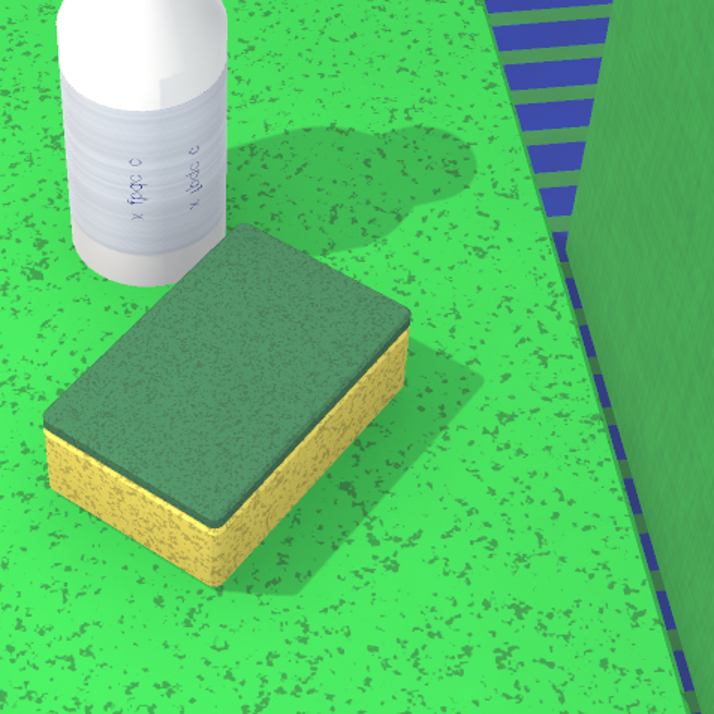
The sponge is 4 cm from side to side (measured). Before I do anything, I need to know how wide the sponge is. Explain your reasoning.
Actual size ≈ 4.0 cm (given)
Answer: 4.0 cm
